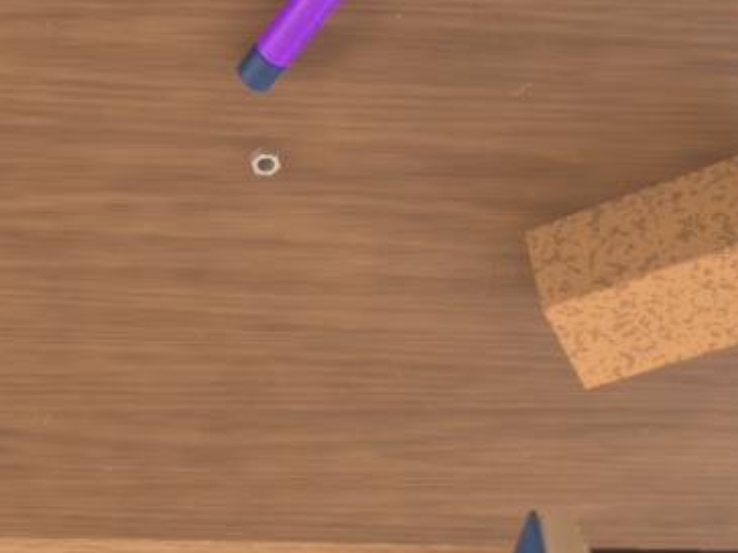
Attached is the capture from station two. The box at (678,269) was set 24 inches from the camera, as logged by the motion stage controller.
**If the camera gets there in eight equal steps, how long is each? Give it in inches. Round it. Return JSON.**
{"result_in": 3}

